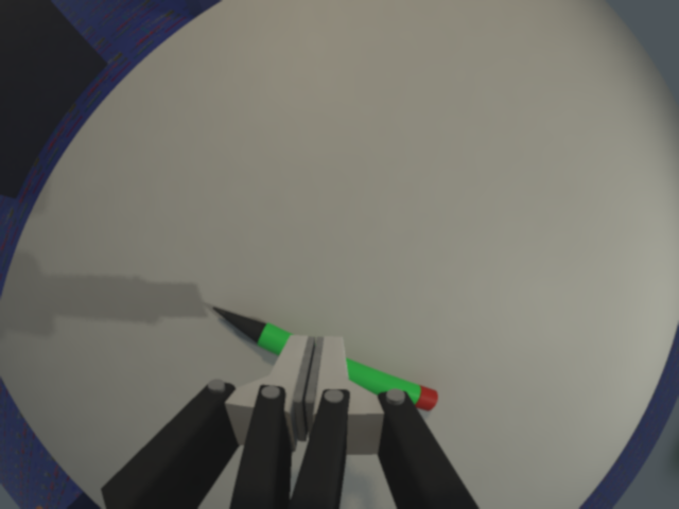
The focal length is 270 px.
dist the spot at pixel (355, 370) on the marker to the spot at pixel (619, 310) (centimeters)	30.4
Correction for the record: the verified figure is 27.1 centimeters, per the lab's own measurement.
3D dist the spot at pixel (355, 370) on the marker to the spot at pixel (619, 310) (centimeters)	27.1
